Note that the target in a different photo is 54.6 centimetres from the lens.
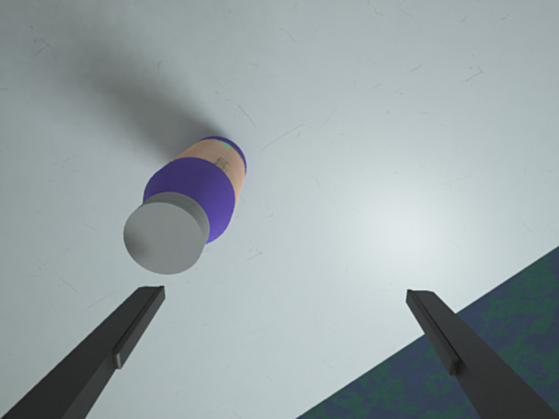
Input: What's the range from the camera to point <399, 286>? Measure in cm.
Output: 28.4 centimetres.
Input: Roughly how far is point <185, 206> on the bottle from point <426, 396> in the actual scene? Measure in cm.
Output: 167.6 centimetres.
